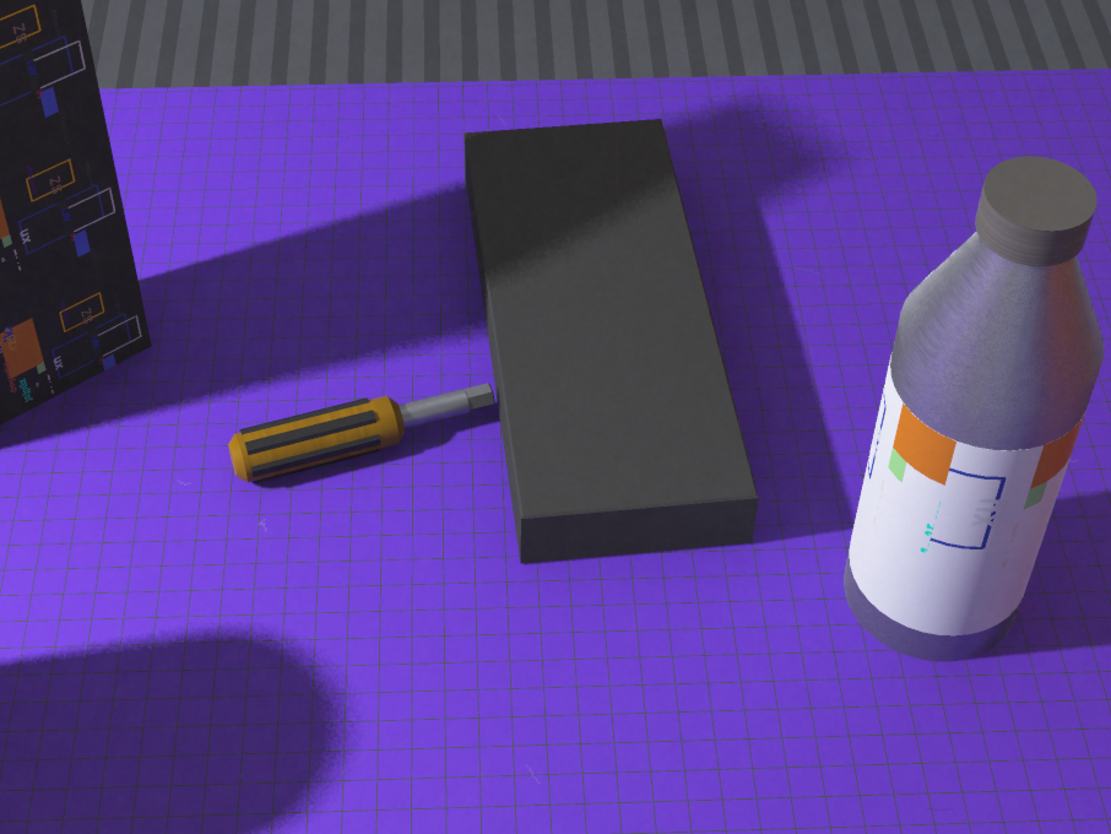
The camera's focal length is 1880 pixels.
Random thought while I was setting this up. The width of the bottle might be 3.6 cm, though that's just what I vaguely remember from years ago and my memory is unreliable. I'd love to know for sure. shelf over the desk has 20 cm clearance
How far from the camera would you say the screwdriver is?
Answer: Maybe 66.3 cm.
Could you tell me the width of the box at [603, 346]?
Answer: I'd estimate 8.2 cm.
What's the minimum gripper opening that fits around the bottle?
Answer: I'd estimate 5.7 cm.
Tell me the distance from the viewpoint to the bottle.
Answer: 53.3 cm, roughly.
